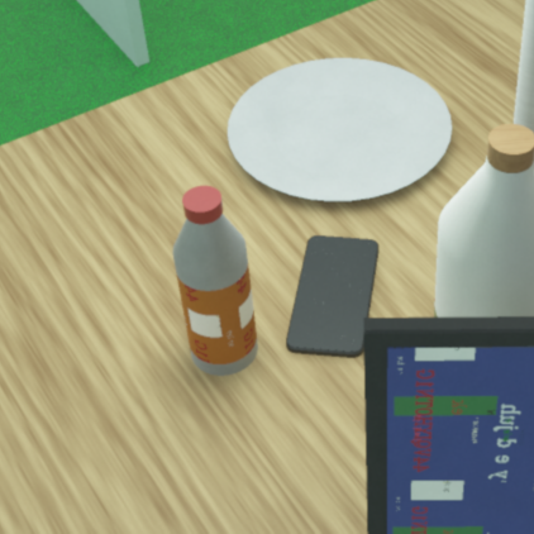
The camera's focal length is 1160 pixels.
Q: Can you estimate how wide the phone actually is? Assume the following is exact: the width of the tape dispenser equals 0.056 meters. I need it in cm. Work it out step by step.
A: Distance from the camera: about 104.0 cm
Opposite edges: (296, 290), (370, 302)
Apparent span = sqrt((370 - 296)^2 + (302 - 290)^2) = 75 px
True span = distance from the camera * apparent span / focal length = 104.0 * 75 / 1160 = 6.7 cm
